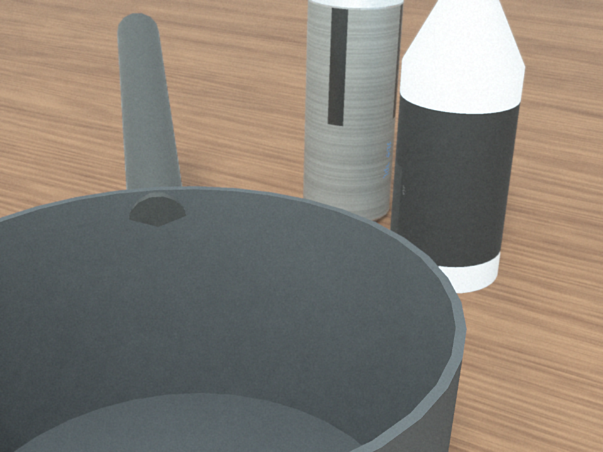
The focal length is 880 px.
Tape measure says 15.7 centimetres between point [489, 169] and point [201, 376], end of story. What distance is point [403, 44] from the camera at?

84.8 centimetres

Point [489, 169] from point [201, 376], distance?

15.7 centimetres

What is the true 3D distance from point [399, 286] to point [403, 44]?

61.2 centimetres

